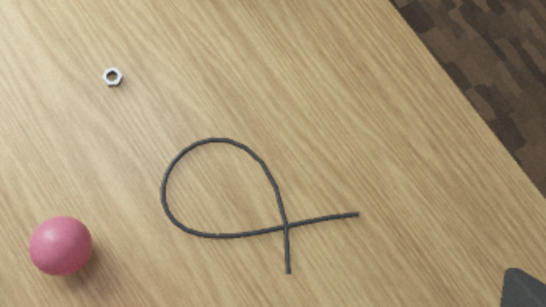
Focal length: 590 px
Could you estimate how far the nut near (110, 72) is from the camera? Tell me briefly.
It's 45.4 centimetres away.

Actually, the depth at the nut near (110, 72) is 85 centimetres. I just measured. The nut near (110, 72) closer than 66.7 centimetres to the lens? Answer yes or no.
No

